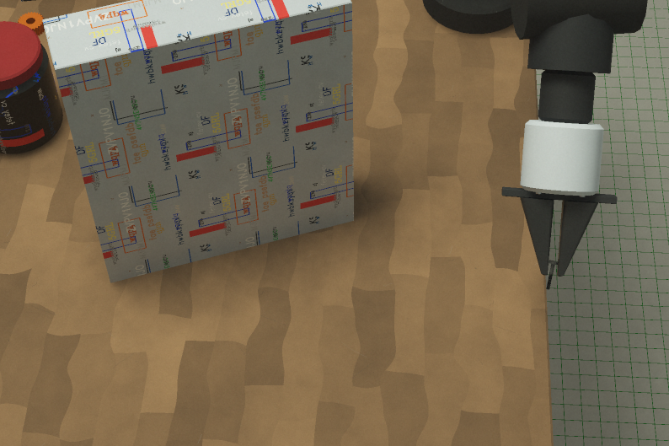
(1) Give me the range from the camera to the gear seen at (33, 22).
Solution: 1.368 meters
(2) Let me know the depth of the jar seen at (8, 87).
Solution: 1.189 meters
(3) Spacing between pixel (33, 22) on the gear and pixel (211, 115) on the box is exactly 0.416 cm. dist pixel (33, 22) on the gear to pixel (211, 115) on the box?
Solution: It looks closer to 0.416 meters, so I'd double-check that 0.416 cm.
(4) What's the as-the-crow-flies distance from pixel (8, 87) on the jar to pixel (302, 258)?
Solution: 0.312 meters
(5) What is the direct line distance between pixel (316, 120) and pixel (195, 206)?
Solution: 0.133 meters
